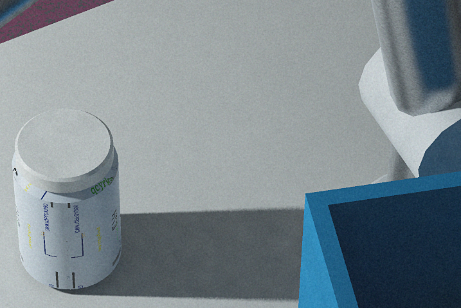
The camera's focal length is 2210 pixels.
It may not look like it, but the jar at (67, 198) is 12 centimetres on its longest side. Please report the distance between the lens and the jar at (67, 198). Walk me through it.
Physical span = 12.0 cm (given)
Edge pixels: (61, 109), (74, 288)
Apparent span = √((74 - 61)² + (288 - 109)²) = 179 px
Distance from the camera = focal length · physical span / apparent span = 2210 · 12.0 / 179 = 148.2 cm
